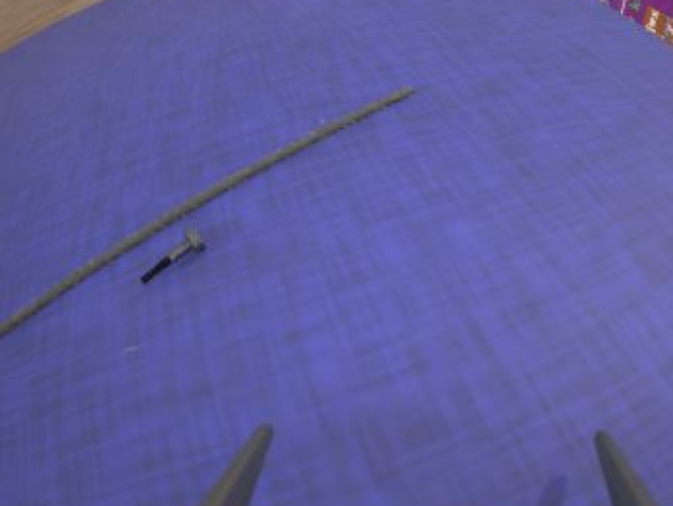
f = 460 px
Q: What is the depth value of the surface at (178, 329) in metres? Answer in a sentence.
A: The distance between the lens and the surface at (178, 329) is 0.144 m.
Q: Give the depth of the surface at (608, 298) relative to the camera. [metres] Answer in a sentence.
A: The surface at (608, 298) sits 0.125 m from the camera.
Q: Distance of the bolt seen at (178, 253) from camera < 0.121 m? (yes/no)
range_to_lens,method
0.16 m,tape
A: no
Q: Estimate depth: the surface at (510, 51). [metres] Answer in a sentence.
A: The camera is separated from the surface at (510, 51) by 0.235 m.
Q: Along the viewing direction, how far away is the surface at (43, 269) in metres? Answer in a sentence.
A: The distance between the lens and the surface at (43, 269) is 0.179 m.
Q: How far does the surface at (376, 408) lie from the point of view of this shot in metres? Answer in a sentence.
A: The surface at (376, 408) has a depth from the camera of 0.12 m.
